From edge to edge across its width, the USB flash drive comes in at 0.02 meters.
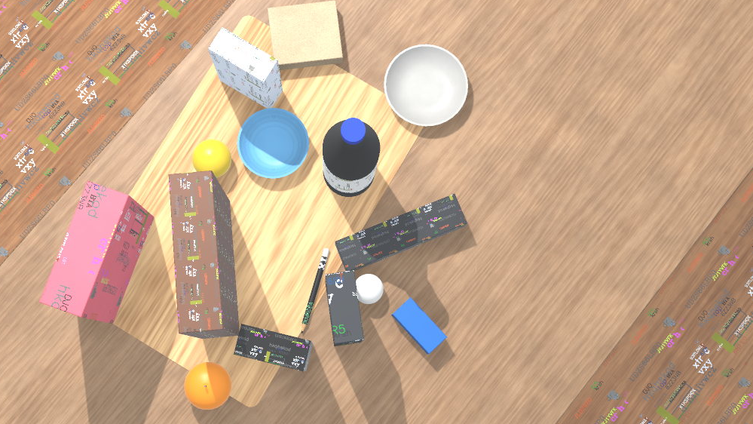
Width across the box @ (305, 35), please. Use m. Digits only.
0.1
